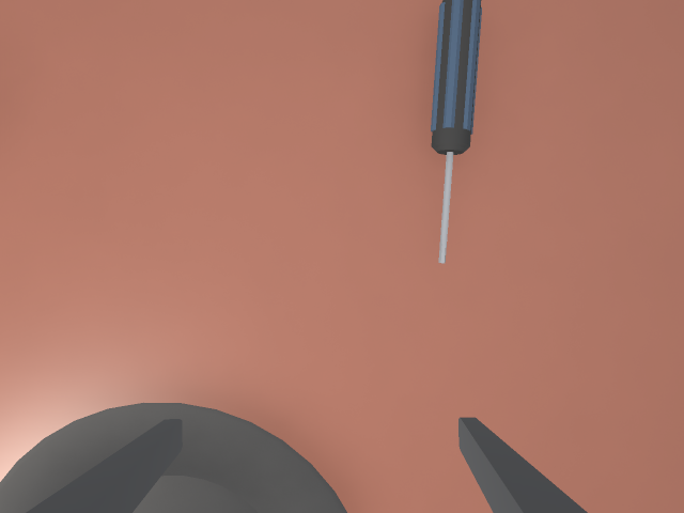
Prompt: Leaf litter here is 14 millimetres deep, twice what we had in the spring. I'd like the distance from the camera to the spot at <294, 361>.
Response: 234 millimetres

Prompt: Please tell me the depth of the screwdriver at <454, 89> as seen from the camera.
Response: 205 millimetres

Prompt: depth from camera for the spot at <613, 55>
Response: 222 millimetres

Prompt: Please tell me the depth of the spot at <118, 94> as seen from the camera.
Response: 229 millimetres

